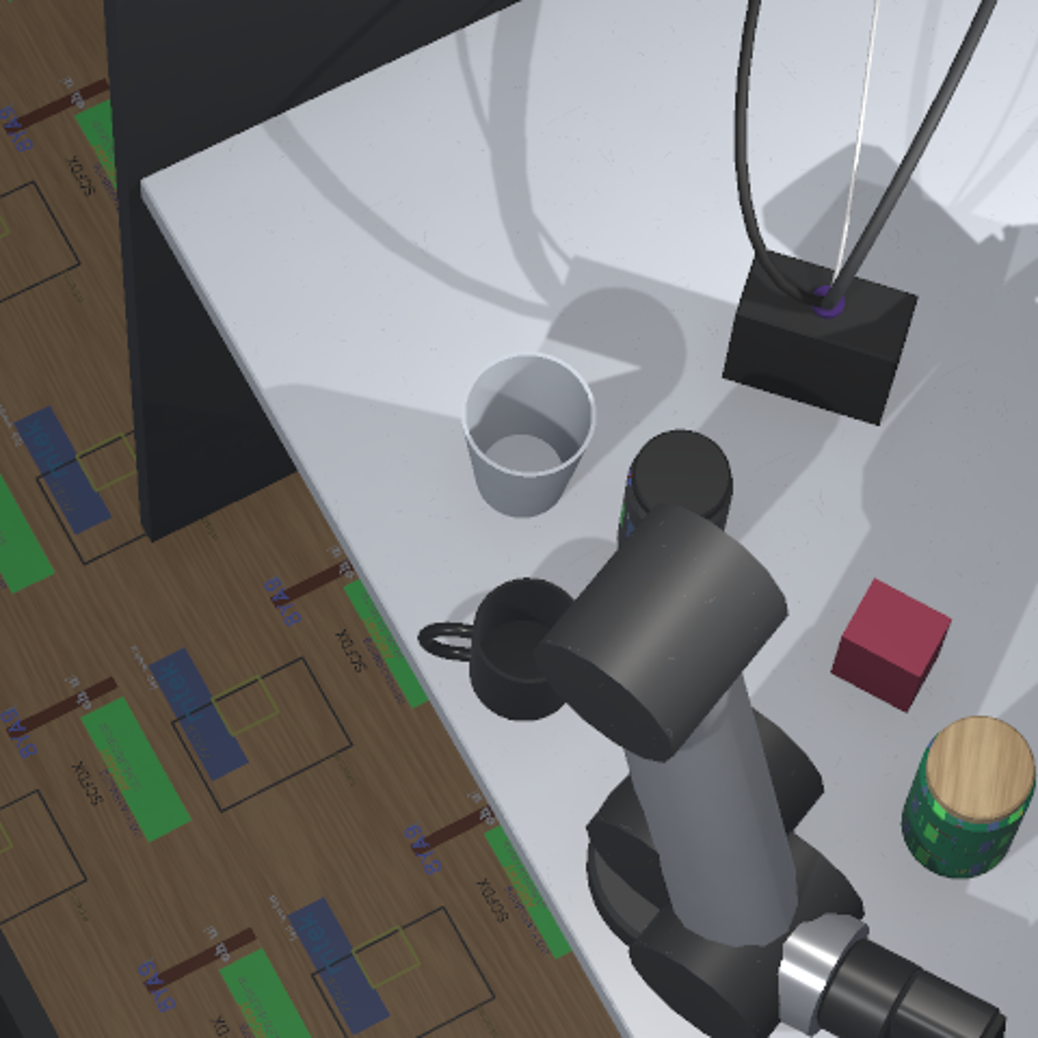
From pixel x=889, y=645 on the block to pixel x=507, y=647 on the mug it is 0.27 meters.
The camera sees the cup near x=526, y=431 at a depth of 3.57 meters.
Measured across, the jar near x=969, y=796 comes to 0.08 meters.
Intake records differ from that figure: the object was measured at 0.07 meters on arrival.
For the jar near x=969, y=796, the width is 0.07 meters.
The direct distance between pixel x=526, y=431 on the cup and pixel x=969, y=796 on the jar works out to 0.4 meters.
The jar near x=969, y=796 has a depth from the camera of 3.1 meters.
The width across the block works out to 0.06 meters.
